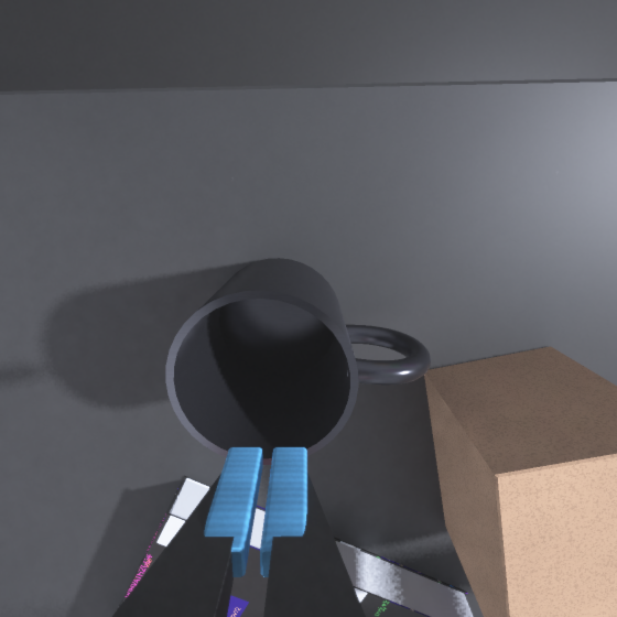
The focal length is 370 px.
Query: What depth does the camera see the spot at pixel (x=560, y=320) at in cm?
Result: 21.1 cm.
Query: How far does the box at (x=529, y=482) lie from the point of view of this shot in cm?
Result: 13.6 cm.
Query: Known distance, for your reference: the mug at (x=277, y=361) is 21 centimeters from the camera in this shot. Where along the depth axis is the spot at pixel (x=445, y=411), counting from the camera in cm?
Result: 18.4 cm.
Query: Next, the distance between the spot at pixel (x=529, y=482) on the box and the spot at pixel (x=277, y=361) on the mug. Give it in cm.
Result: 12.8 cm.
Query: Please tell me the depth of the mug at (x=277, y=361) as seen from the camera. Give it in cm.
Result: 21 cm.
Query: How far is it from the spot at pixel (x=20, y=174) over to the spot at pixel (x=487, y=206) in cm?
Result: 23.8 cm.
